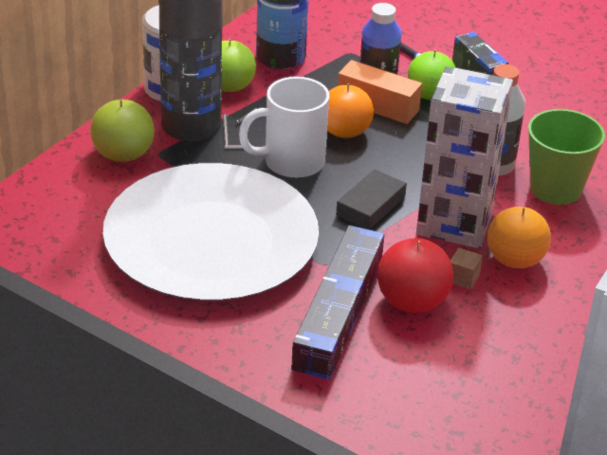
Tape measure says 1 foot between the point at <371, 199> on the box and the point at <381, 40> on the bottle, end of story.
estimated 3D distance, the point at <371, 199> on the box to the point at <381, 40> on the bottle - 1 foot
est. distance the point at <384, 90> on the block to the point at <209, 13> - 1 foot
